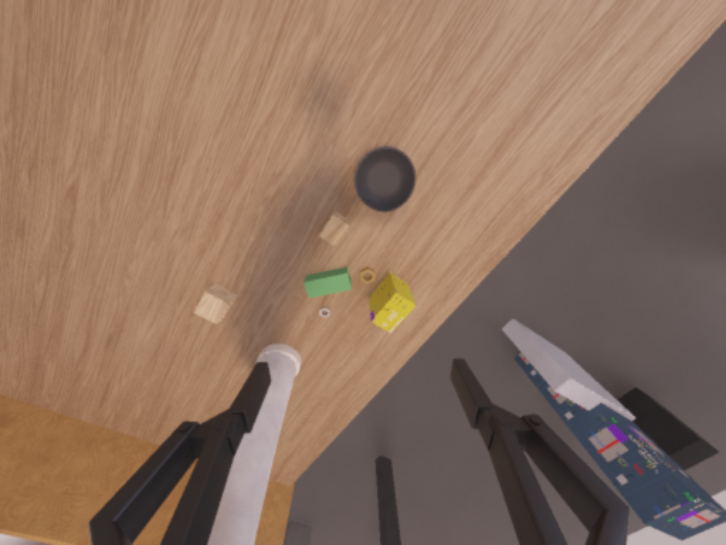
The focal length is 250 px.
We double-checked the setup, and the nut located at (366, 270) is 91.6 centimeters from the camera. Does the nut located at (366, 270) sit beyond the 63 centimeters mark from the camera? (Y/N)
Y
